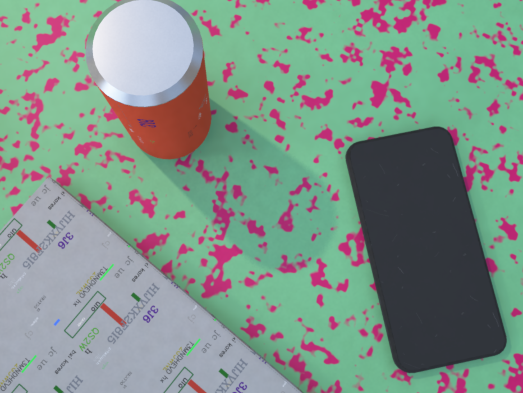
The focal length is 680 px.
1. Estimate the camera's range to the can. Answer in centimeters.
30 cm
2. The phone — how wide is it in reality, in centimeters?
6.8 cm
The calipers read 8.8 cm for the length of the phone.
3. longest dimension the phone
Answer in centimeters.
8.8 cm
